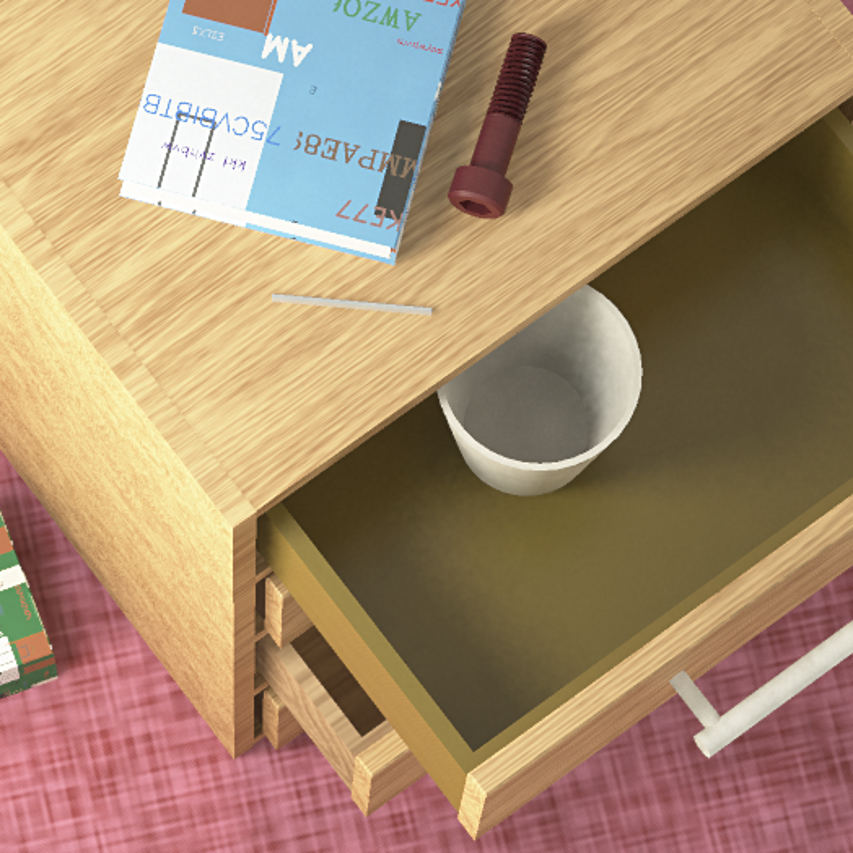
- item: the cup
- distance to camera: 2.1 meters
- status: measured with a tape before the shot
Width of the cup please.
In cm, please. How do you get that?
Distance from the camera ≈ 210.0 cm (as stated)
Endpoints: (467, 461), (636, 341)
Size in the image = √((636 − 467)² + (461 − 341)²) = 207 px
Focal length ≈ 4480 px
Actual size = distance from the camera × size in the image ÷ focal length = 210.0 × 207 ÷ 4480 = 9.7 cm
